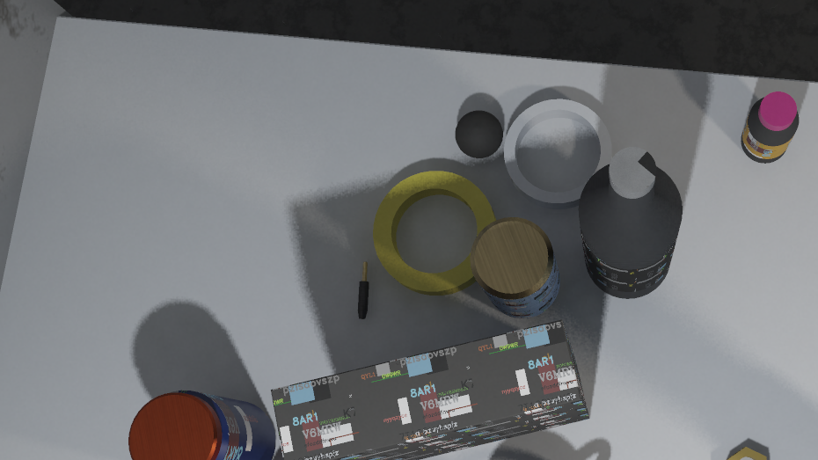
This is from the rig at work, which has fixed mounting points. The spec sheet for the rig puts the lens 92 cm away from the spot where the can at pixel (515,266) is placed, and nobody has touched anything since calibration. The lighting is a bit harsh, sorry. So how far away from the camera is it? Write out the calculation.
Depth = 92.0 cm (your figure)
Answer: 92.0 cm
